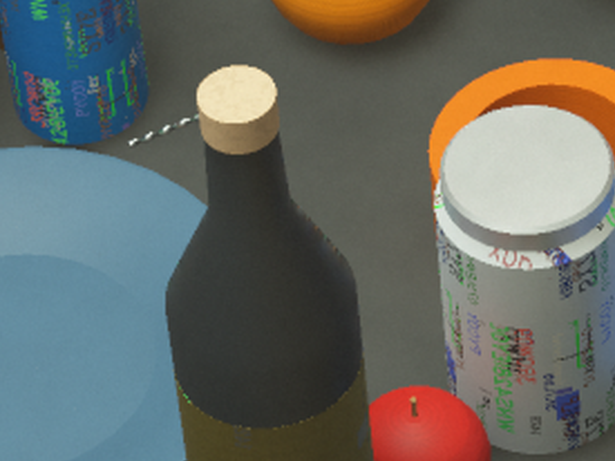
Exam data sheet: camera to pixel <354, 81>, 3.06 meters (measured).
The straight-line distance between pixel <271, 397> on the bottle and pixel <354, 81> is 0.5 meters.
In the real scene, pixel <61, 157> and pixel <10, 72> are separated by 0.07 meters, point to point.
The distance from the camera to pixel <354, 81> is 3.06 meters.
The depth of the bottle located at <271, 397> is 2.59 meters.
